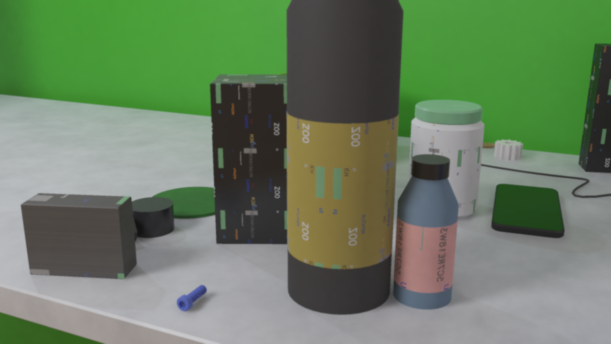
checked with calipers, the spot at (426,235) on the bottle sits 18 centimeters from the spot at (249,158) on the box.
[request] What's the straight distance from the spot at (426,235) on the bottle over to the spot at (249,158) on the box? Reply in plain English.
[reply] It comes to 18 centimeters.
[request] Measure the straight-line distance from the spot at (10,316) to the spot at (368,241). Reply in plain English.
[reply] It comes to 140.2 centimeters.
